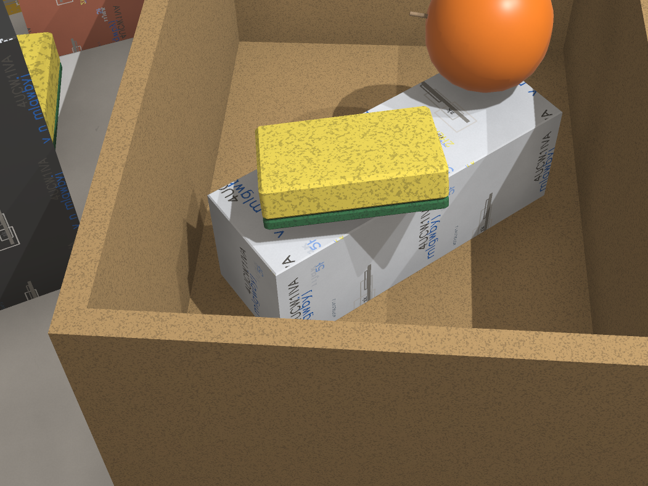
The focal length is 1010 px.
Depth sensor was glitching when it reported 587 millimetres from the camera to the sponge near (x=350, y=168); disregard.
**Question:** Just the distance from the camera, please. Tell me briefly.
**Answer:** Looks like 511 millimetres.

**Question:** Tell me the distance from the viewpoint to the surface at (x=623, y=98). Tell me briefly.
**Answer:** 530 millimetres from the camera.

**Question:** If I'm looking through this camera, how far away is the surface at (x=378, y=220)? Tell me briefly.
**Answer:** Somewhere near 543 millimetres.

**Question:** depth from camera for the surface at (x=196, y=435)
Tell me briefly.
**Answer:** Close to 445 millimetres.

